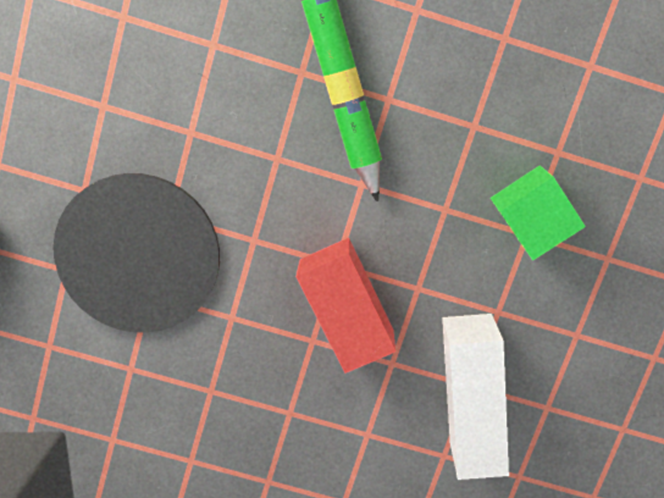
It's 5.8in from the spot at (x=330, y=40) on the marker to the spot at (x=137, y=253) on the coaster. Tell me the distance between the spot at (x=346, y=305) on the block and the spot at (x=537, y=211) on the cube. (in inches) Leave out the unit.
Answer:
4.1
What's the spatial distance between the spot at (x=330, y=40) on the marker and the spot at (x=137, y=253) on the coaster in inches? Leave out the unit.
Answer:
5.8
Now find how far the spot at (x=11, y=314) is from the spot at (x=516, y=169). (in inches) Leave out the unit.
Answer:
10.9
